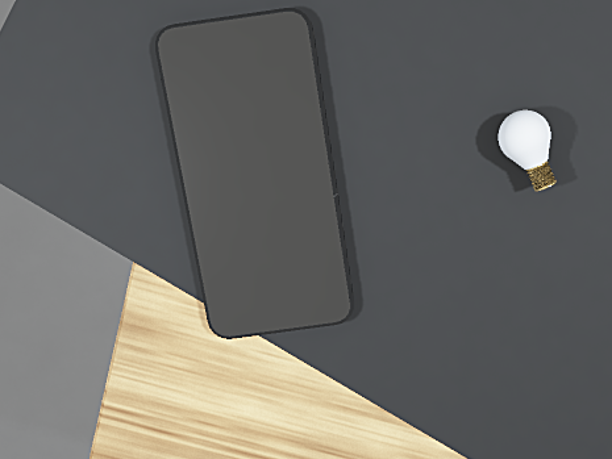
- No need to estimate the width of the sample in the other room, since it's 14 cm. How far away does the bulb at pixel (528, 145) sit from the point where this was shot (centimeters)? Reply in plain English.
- The distance from the camera to the bulb at pixel (528, 145) is 33.8 cm.
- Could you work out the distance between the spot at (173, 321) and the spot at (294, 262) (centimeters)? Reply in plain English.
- Straight-line distance, the spot at (173, 321) to the spot at (294, 262): 7.5 cm.
